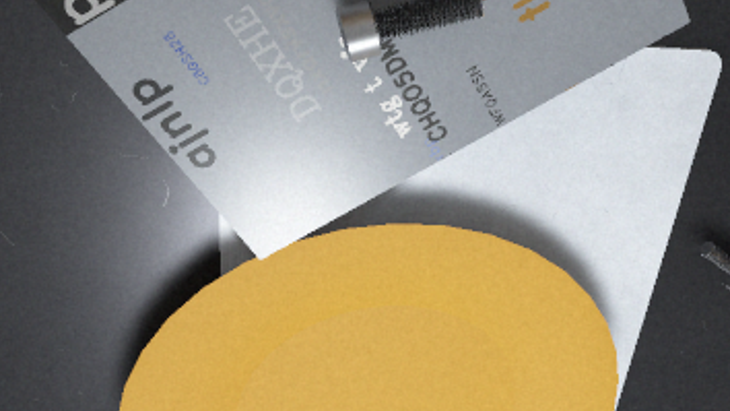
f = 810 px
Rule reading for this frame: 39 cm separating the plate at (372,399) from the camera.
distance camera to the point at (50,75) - 30 cm
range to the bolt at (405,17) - 25 cm
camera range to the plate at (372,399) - 39 cm
